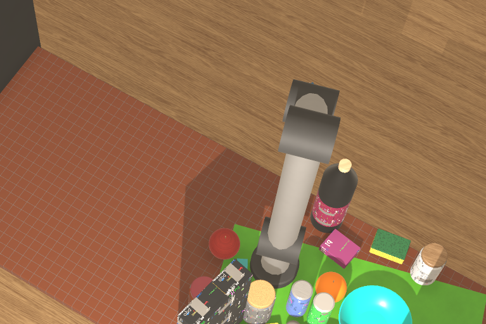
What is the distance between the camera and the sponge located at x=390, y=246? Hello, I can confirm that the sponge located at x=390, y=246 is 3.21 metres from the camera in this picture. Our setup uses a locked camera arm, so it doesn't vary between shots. The range from the camera to the sponge located at x=390, y=246 is 3.21 metres.
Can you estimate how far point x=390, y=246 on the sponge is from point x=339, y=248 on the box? The 3D distance between point x=339, y=248 on the box and point x=390, y=246 on the sponge comes to 0.15 metres.
